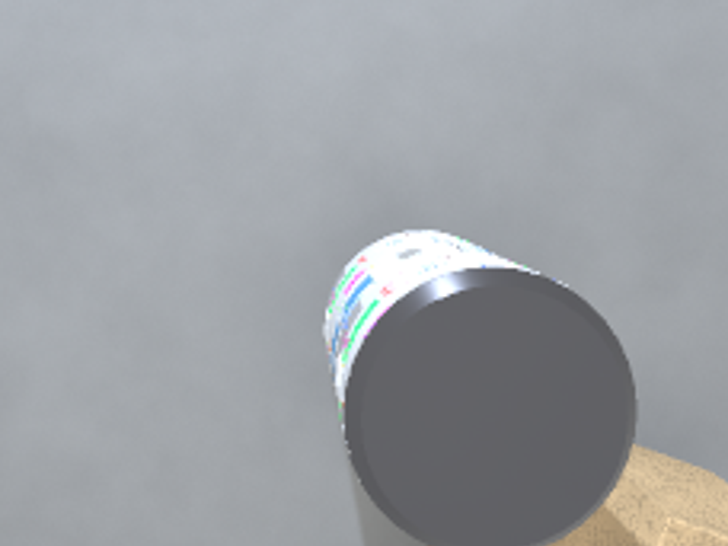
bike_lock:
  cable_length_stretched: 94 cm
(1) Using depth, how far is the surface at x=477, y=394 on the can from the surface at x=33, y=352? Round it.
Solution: About 18 cm, straight-line.
